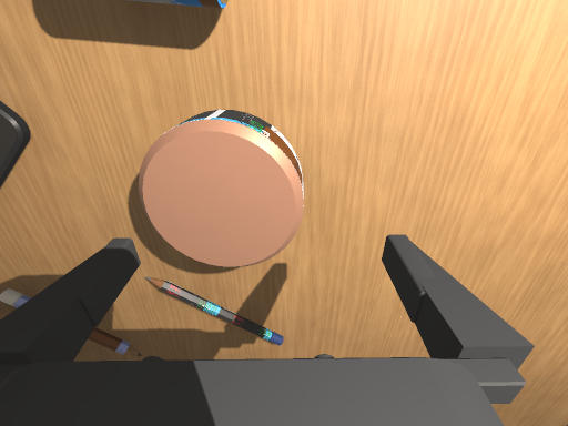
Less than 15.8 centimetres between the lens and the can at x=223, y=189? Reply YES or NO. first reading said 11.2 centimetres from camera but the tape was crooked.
YES.
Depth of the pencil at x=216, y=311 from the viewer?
About 21.7 centimetres.
